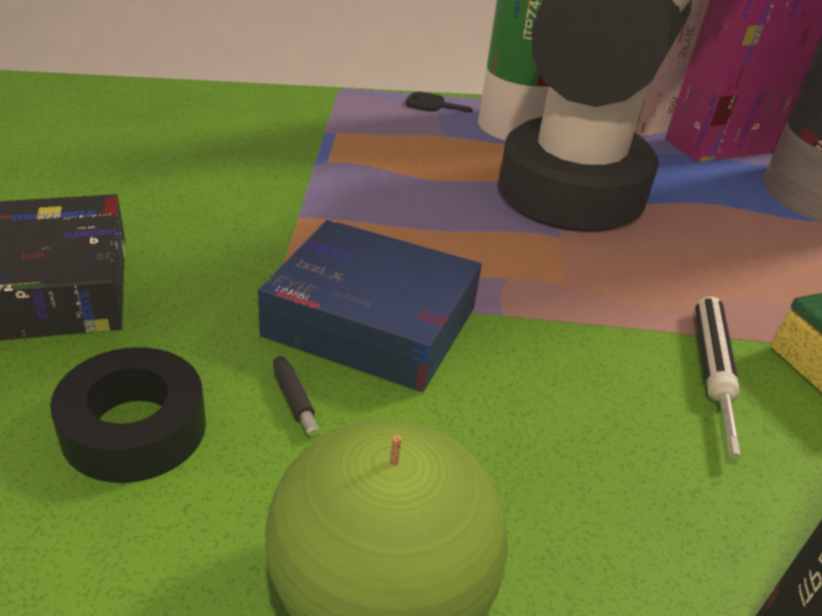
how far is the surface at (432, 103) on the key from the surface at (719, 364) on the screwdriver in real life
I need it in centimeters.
31.6 centimeters
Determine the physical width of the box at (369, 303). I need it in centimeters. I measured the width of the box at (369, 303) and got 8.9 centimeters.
8.9 centimeters
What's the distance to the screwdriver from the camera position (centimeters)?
35.2 centimeters
